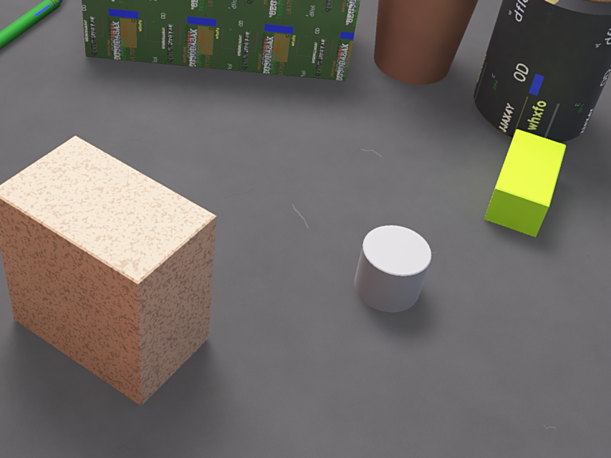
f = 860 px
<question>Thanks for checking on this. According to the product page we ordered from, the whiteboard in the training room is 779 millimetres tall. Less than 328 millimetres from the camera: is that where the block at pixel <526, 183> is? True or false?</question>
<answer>False</answer>
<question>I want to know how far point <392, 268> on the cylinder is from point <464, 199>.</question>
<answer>~113 millimetres</answer>
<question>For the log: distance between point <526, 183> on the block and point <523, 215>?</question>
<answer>~19 millimetres</answer>
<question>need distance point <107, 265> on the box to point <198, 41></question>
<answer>~276 millimetres</answer>
